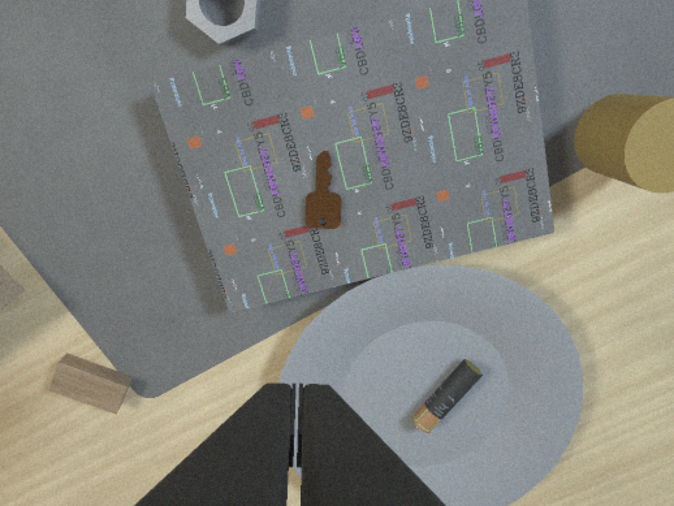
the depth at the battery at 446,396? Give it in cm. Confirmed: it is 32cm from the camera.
32cm

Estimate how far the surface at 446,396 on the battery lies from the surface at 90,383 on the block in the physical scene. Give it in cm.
20.8cm

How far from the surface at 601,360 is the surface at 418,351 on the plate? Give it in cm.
11.5cm

